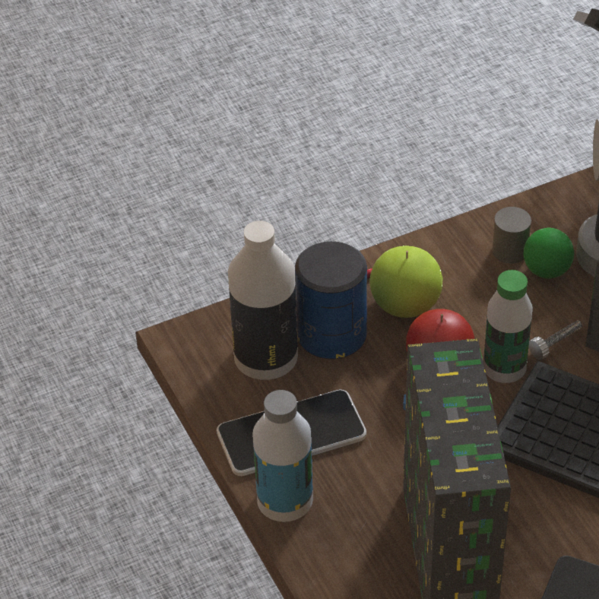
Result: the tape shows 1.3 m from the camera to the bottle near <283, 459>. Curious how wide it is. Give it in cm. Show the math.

Depth = 130.0 cm (from the question)
Edges: (254, 456), (311, 454)
Size in the image = sqrt((311 - 254)**2 + (456 - 454)**2) = 57 px
Focal length ~ 1800 px
Real size = depth * size in the image / focal length = 130.0 * 57 / 1800 = 4.1 cm
